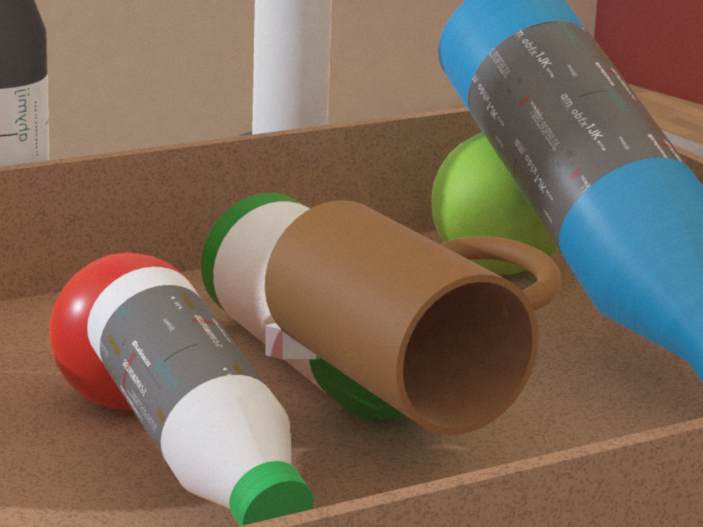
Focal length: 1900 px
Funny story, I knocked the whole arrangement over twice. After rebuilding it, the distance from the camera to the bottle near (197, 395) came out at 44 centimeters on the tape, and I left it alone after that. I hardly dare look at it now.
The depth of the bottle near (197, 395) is 44 centimeters.
